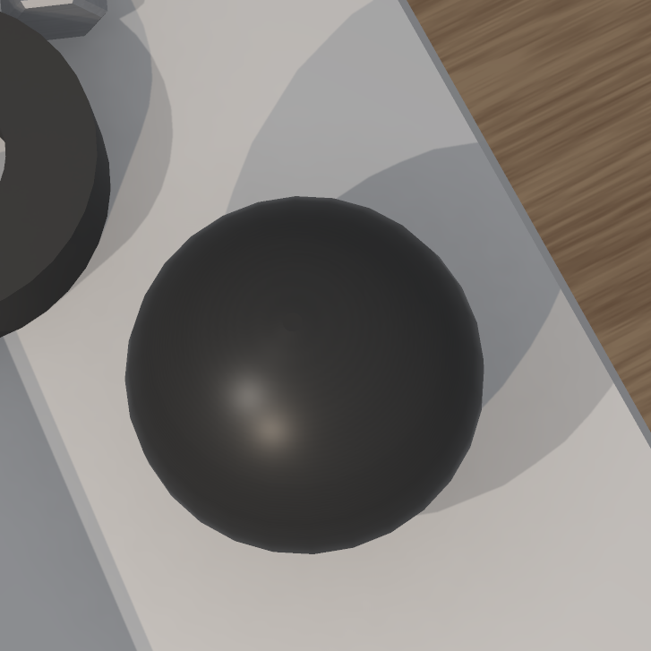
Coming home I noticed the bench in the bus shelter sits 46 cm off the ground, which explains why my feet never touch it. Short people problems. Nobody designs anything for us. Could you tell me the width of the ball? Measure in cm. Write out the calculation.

Depth ≈ 48.2 cm
Endpoints: (139, 441), (470, 308)
Size in the image = sqrt((470 - 139)^2 + (441 - 308)^2) = 357 px
Focal length ≈ 2640 px
Actual size = depth * size in the image / focal length = 48.2 * 357 / 2640 = 6.5 cm
